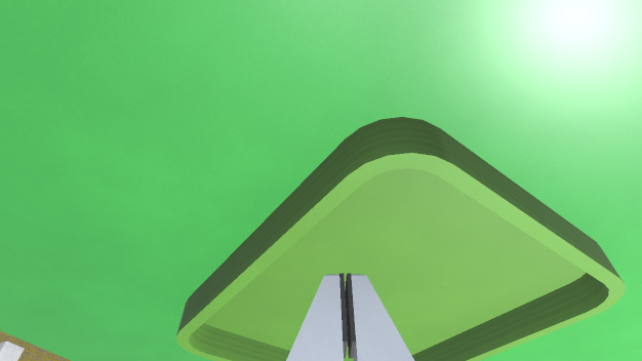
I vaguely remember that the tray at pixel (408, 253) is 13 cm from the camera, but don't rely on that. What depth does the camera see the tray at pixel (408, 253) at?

approx. 15.7 cm

